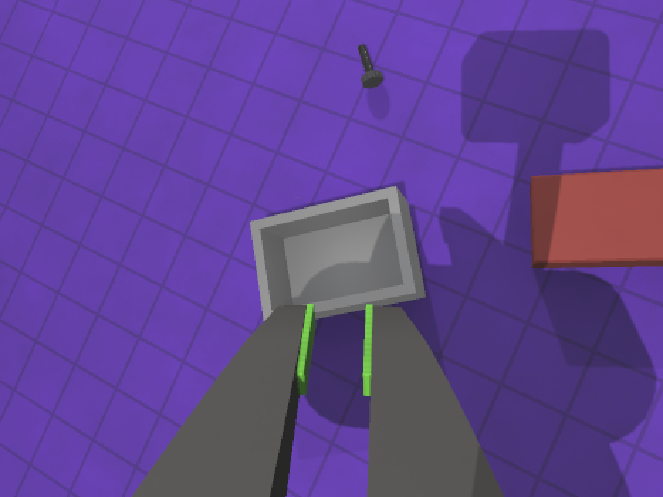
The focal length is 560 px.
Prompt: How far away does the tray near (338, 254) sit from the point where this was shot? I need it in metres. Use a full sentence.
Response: The camera sees the tray near (338, 254) at a depth of 0.357m.

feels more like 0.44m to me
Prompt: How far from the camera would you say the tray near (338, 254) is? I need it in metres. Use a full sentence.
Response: The depth of the tray near (338, 254) is 0.357m.

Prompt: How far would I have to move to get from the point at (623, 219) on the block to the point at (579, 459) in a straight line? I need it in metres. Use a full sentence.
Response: The direct distance between the point at (623, 219) on the block and the point at (579, 459) works out to 0.134m.

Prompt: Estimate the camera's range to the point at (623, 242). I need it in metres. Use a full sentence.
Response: The z-distance from the camera to the point at (623, 242) is 0.282m.

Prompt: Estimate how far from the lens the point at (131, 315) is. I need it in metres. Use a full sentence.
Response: Relative to the camera, the point at (131, 315) sits at a depth of 0.401m.

